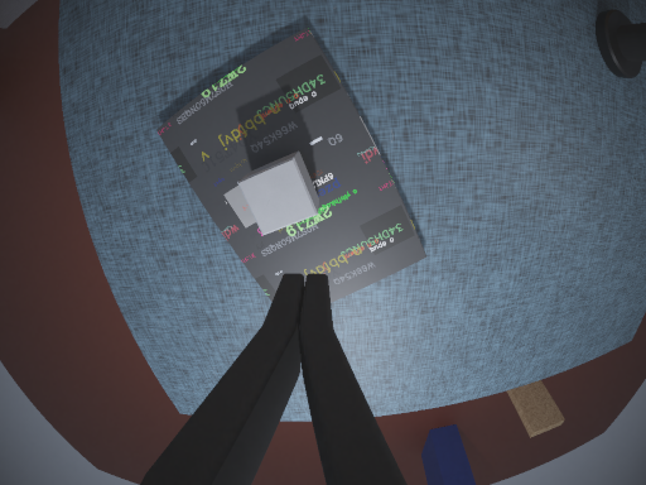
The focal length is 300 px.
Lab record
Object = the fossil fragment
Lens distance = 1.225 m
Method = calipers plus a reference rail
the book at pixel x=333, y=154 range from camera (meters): 0.243
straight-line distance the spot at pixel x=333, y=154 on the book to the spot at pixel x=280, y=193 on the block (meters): 0.064
